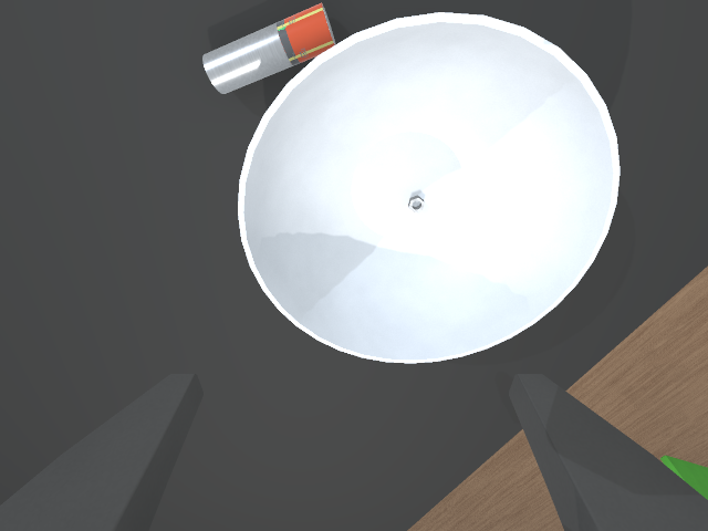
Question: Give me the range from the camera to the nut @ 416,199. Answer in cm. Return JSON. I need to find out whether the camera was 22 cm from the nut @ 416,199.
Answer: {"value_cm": 23.6}

